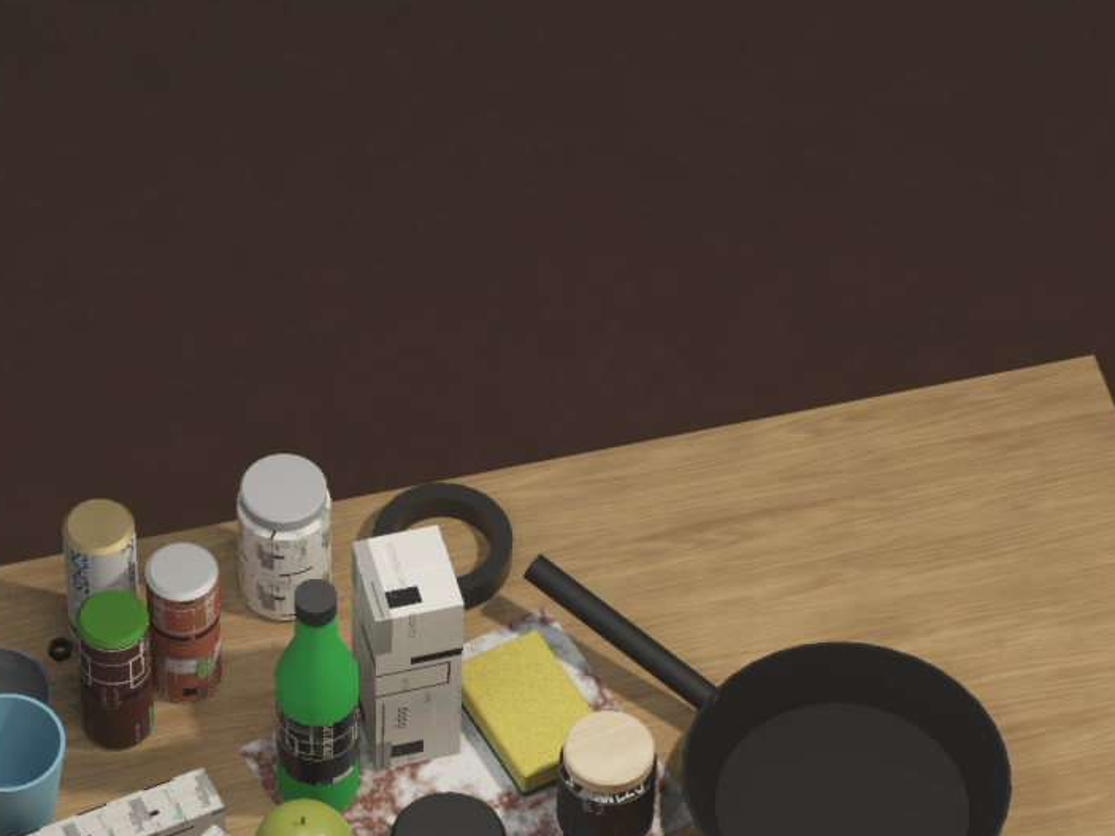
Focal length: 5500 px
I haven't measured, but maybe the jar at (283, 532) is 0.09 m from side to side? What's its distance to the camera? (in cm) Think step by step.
Actual span ≈ 6.8 cm
Opposite edges: (238, 536), (330, 536)
Span in pixels = 330 − 238 = 92 px
Depth = focal length × actual span ÷ span in pixels = 5500 × 6.8 ÷ 92 = 406.5 cm
